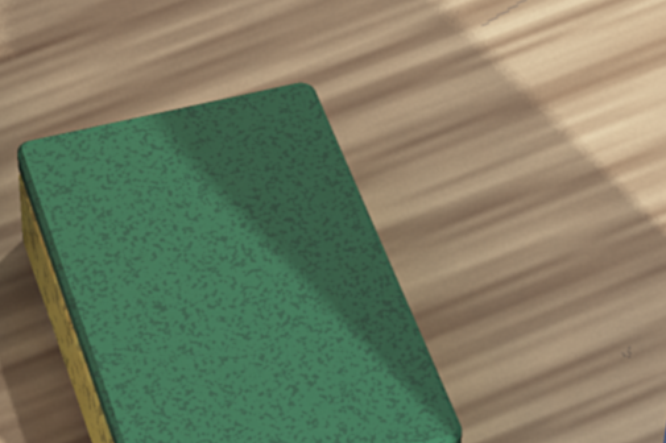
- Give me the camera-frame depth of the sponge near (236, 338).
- 602 mm
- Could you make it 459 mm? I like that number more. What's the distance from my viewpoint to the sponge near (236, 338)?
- 602 mm
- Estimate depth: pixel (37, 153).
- 630 mm
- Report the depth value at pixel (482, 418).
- 627 mm
